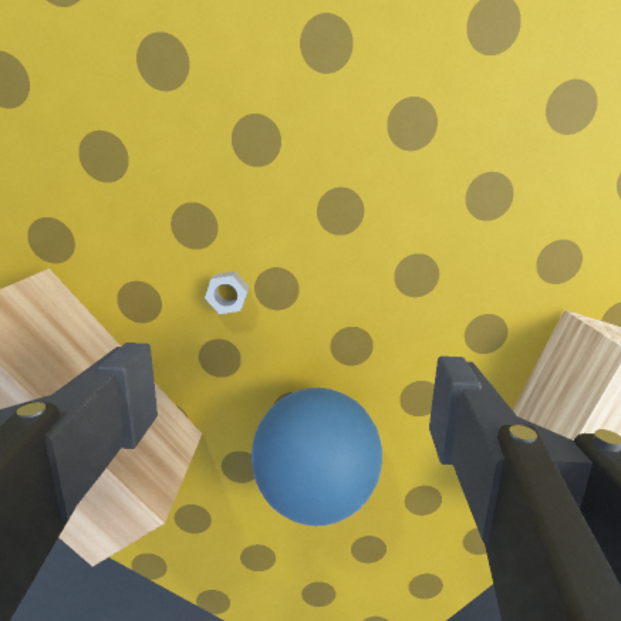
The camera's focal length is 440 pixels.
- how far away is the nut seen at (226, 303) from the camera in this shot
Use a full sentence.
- The camera is separated from the nut seen at (226, 303) by 197 millimetres.
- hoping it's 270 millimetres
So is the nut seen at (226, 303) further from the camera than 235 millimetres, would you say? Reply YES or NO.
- NO.
